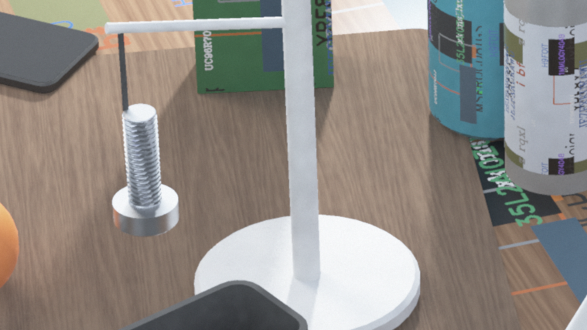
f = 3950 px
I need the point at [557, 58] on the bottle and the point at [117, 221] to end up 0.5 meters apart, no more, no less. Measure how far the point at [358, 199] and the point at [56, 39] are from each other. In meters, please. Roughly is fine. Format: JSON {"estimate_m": 0.3}
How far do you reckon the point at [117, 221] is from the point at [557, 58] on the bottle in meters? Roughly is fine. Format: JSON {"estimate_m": 0.3}
